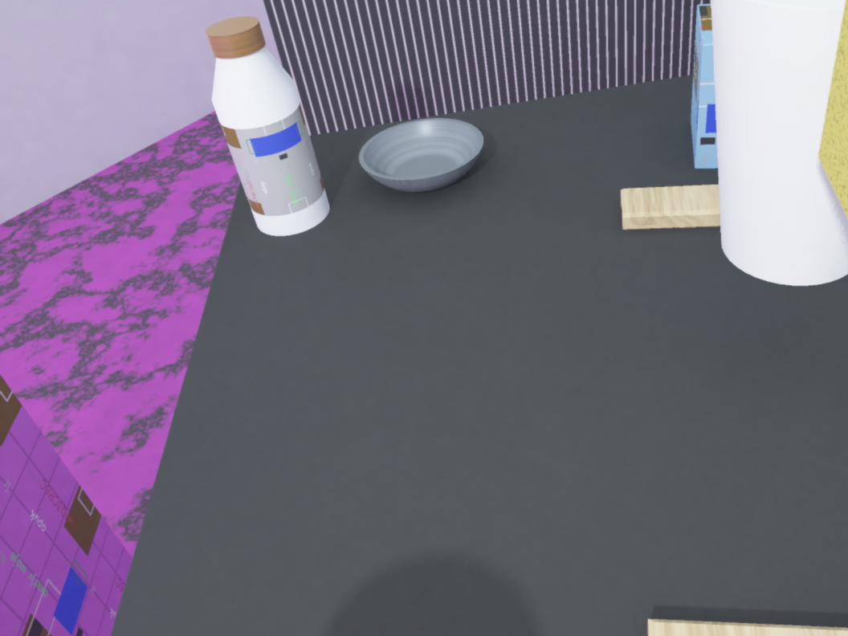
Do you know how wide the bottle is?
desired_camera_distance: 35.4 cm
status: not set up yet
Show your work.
Distance from the camera ≈ 44.6 cm
Edge pixels: (226, 138), (302, 112)
Size in the image = sqrt((302 - 226)^2 + (138 - 112)^2) = 80 px
Focal length ≈ 760 px
Real size = distance from the camera * size in the image / focal length = 44.6 * 80 / 760 = 4.7 cm
